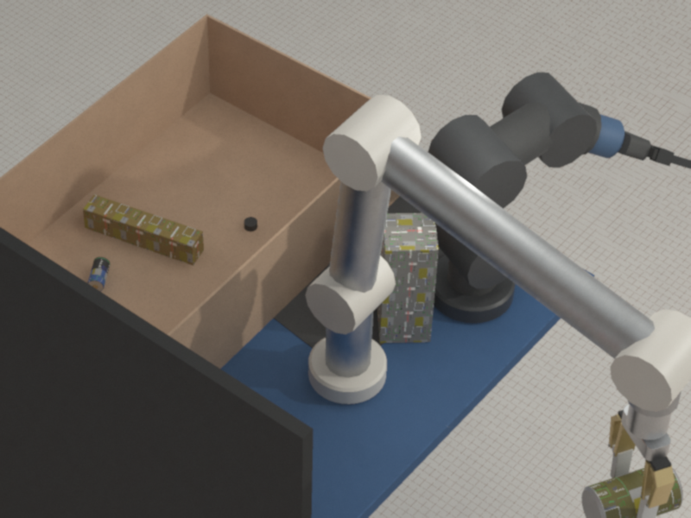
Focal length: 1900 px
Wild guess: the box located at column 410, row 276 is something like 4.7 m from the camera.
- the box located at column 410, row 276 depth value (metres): 2.73
